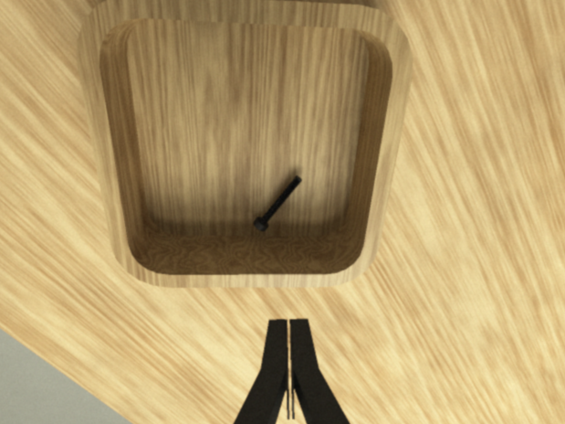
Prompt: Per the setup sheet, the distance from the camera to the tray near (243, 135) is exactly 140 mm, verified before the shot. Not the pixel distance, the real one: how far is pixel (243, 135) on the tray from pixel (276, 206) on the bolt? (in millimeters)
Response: approximately 29 mm

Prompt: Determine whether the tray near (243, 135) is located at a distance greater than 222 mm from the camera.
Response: no

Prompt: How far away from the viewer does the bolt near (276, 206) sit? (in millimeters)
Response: approximately 149 mm

